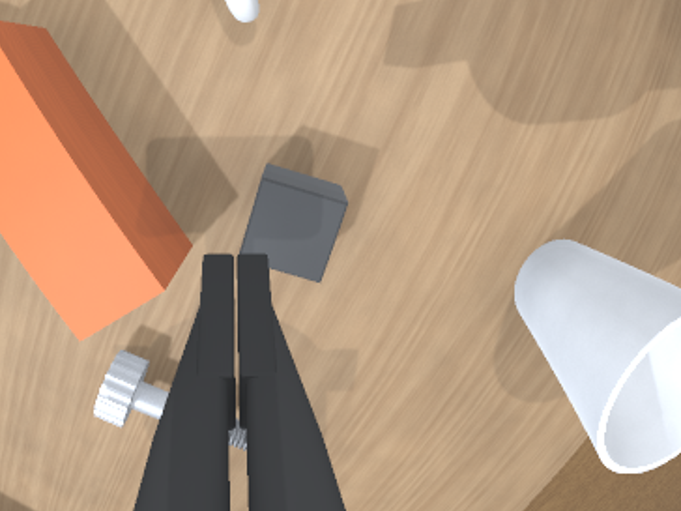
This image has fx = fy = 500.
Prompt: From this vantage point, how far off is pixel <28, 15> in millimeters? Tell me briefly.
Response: Close to 184 mm.

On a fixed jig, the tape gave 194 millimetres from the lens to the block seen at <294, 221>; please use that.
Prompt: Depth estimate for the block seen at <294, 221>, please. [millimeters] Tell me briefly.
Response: The stated value is 194 mm.

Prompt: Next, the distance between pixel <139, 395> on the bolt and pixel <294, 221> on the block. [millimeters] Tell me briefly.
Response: It comes to 122 mm.

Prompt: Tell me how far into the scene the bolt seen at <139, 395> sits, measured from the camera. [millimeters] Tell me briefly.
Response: It's 229 mm away.

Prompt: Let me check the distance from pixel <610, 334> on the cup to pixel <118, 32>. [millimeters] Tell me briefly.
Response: It comes to 236 mm.

